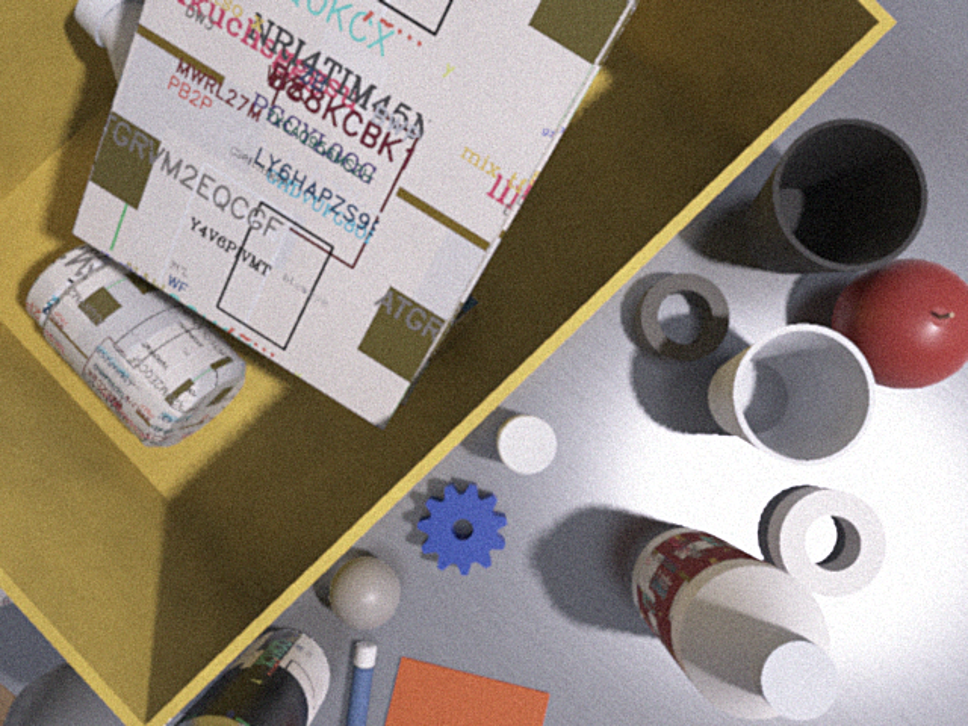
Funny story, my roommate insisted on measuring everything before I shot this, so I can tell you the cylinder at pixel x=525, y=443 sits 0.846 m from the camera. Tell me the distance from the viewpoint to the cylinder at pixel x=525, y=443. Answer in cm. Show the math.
Depth = 84.6 cm (as stated)
Answer: 84.6 cm
